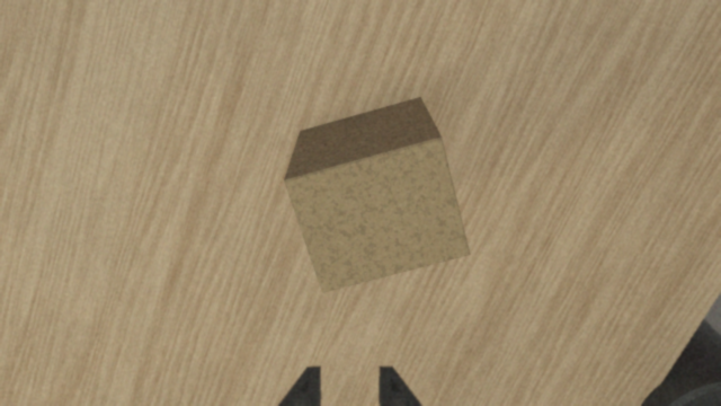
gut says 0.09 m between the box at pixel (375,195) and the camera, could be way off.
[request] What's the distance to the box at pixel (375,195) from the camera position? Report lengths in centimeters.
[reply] 25.1
